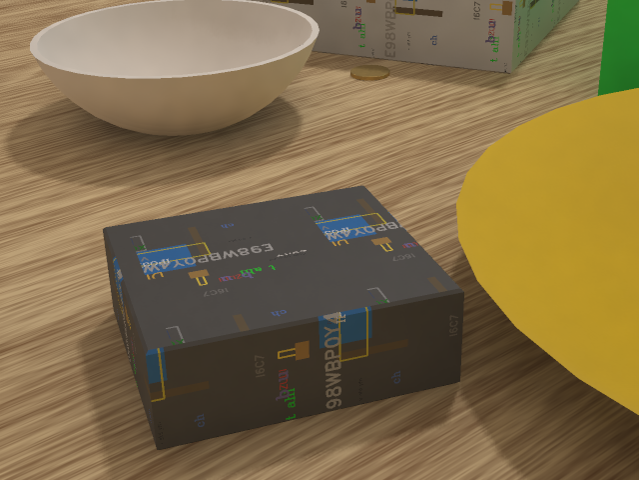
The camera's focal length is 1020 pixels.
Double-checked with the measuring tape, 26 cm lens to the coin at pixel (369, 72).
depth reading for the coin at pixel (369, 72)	26 cm
